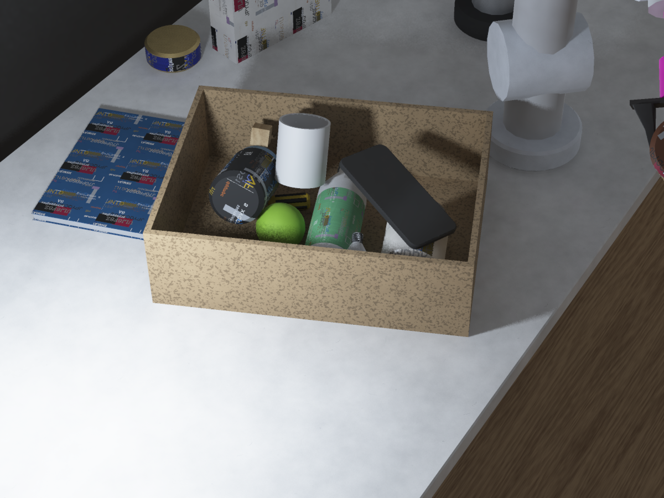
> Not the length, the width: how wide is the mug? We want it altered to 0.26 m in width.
0.06 m
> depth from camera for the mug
1.78 m
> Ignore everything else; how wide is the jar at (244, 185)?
0.07 m
